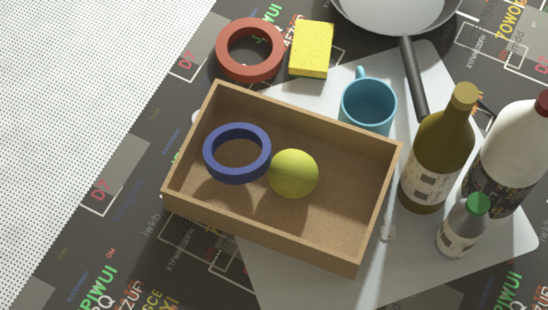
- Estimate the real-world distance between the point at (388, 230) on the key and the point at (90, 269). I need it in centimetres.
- roughly 44.1 cm
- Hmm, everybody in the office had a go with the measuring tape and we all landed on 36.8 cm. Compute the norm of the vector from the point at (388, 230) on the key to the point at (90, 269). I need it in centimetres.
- 36.8 cm
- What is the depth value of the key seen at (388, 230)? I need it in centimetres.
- roughly 95.9 cm
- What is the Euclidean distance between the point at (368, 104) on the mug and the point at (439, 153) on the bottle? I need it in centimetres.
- roughly 22.6 cm
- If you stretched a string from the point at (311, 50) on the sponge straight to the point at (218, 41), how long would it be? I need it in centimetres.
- roughly 12.8 cm
